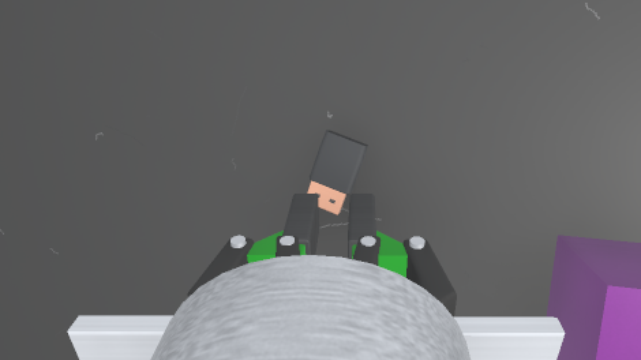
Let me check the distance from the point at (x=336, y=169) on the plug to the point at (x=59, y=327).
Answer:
0.154 m
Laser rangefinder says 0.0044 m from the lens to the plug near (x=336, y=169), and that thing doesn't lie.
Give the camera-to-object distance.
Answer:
About 0.166 m, going by the photo. Is 0.0044 m a typo?
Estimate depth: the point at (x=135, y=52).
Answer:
0.187 m
